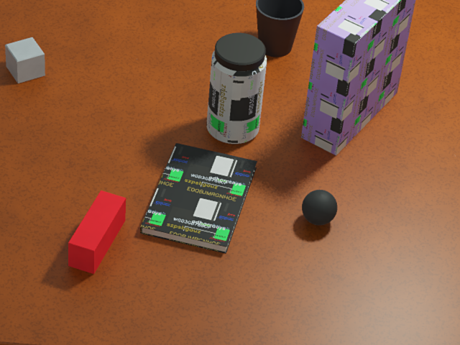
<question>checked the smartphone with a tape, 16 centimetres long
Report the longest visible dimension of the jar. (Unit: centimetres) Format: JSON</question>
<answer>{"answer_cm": 16}</answer>
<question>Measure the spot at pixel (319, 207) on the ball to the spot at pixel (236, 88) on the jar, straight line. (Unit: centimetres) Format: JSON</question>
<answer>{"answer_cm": 21}</answer>
